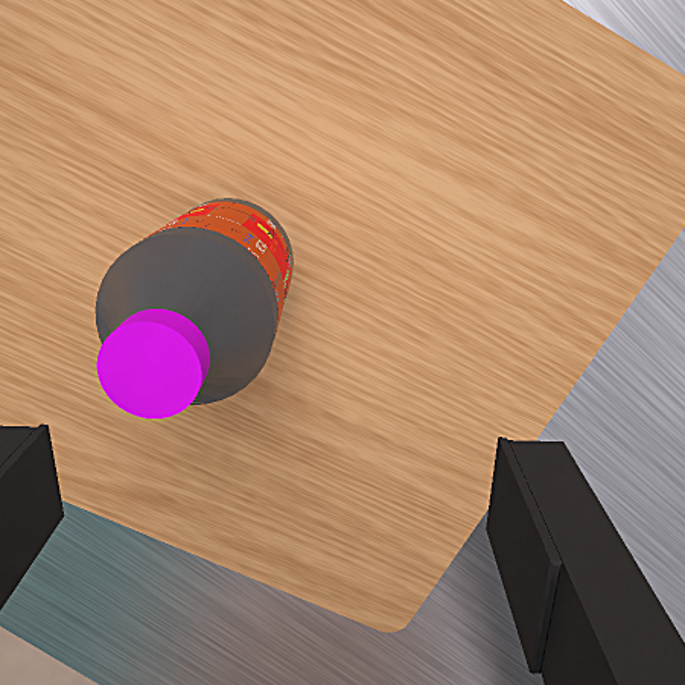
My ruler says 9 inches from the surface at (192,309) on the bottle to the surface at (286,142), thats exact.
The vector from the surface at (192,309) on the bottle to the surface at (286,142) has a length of 9 inches.
